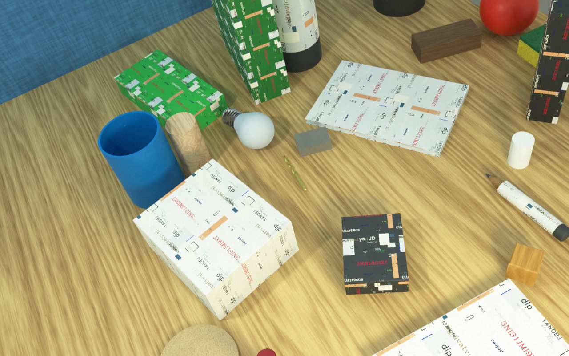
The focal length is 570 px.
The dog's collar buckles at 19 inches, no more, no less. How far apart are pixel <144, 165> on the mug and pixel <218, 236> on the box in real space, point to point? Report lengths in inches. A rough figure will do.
6 inches
